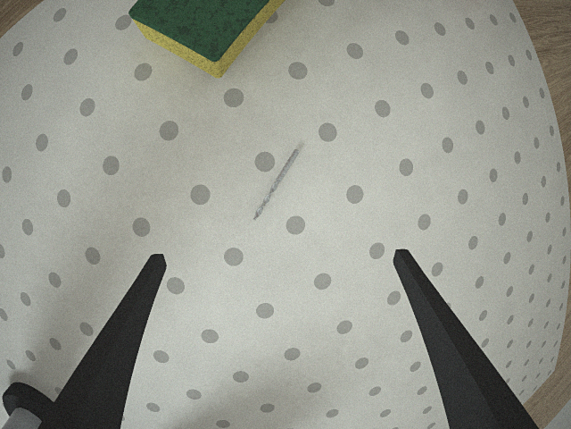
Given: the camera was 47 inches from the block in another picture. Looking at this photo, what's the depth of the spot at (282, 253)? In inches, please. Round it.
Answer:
8 inches.
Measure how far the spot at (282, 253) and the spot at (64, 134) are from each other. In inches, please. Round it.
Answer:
7 inches.
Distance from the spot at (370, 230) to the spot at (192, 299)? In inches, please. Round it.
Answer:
5 inches.
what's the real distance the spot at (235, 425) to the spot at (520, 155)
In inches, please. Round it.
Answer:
15 inches.
